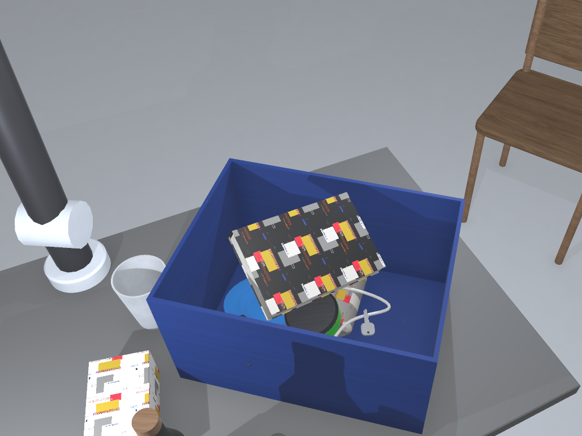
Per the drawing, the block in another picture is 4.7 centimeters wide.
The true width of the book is 13.8 centimeters.
